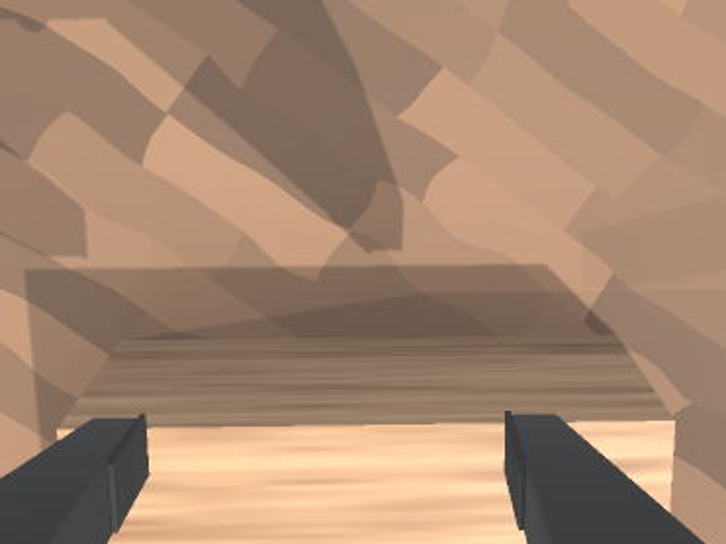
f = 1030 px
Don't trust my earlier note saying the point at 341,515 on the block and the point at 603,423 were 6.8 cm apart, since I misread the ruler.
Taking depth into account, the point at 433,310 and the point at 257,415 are 4.8 cm apart.
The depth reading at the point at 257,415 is 16.6 cm.
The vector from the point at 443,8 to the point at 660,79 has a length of 4.2 cm.
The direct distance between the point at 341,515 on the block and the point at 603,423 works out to 4.4 cm.
